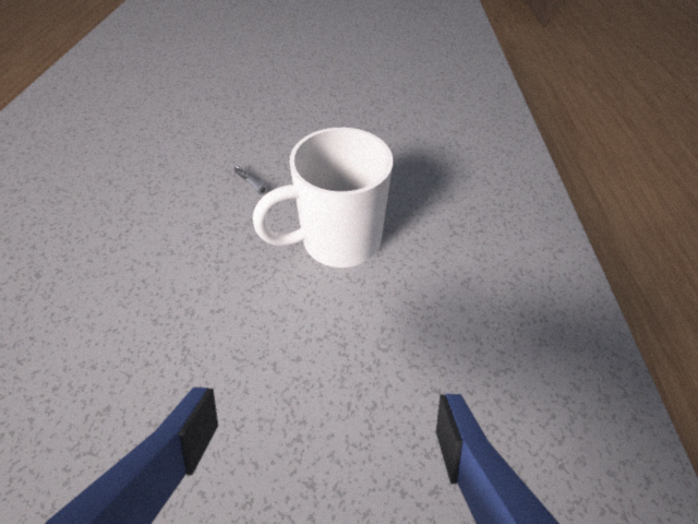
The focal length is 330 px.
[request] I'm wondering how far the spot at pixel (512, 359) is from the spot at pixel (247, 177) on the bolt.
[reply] approximately 29.3 centimetres
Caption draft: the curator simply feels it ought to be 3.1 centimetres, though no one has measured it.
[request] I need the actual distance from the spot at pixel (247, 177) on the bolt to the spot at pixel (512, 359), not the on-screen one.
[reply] approximately 29.3 centimetres
